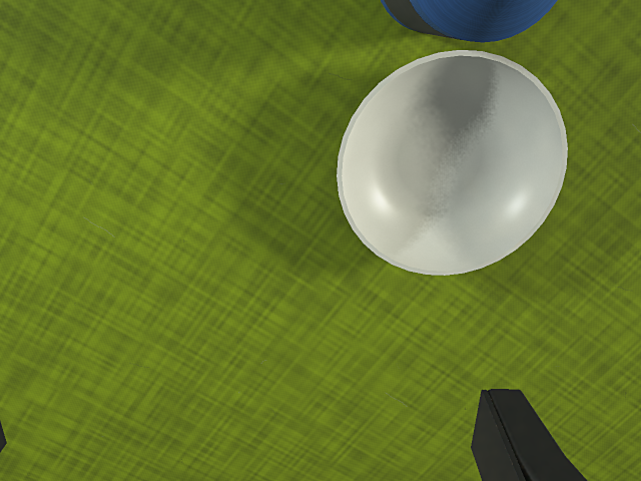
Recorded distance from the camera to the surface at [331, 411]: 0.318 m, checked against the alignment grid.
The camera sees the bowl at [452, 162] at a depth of 0.258 m.
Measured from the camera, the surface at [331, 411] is 0.318 m away.
